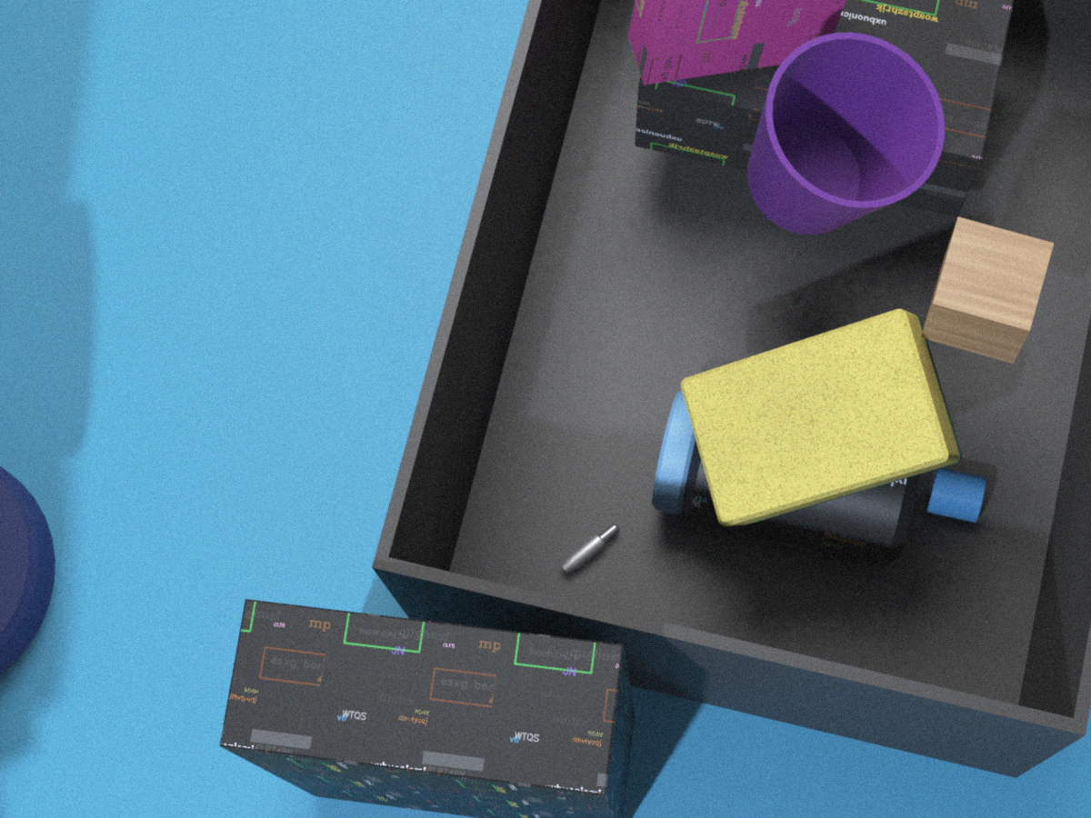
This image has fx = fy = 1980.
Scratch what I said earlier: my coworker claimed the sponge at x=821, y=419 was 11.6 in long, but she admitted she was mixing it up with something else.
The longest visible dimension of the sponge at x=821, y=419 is 4.4 in.
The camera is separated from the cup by 36.9 in.
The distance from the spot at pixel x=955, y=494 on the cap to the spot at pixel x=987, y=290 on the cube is 5.9 in.
